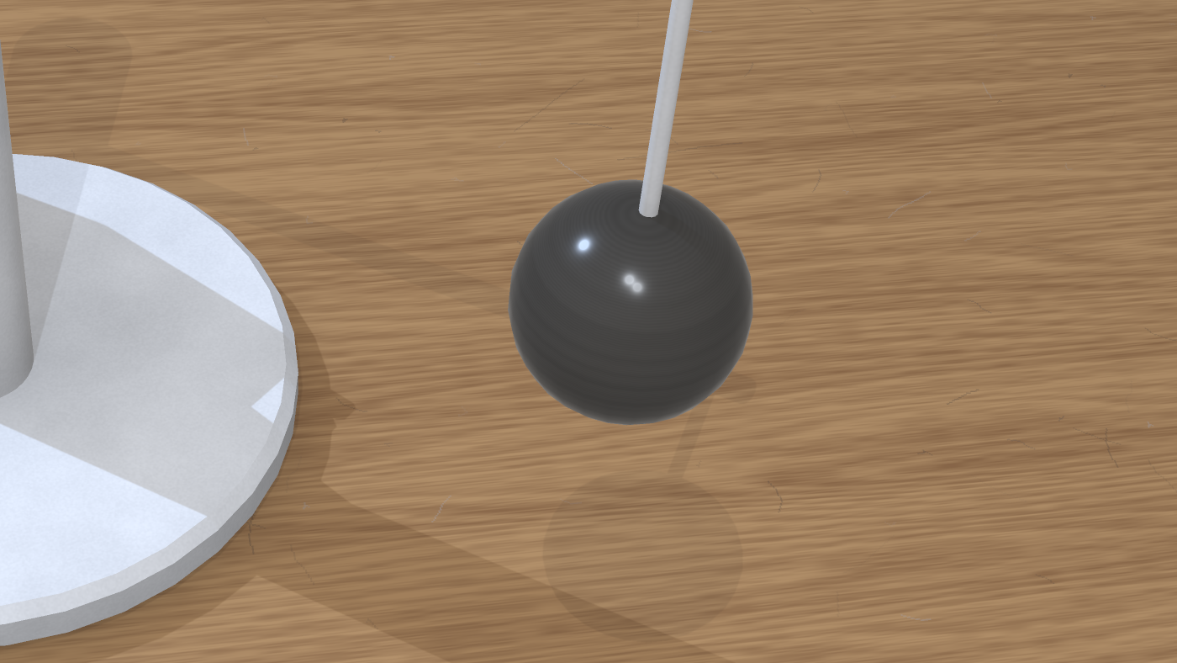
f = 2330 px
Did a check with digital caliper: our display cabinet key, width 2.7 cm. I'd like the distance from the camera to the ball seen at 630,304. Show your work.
Actual size ≈ 4.2 cm
Opposite edges: (520, 250), (741, 353)
Size in the image = √((741 - 520)² + (353 - 250)²) = 244 px
Depth = focal length × actual size / size in the image = 2330 × 4.2 / 244 = 40.1 cm
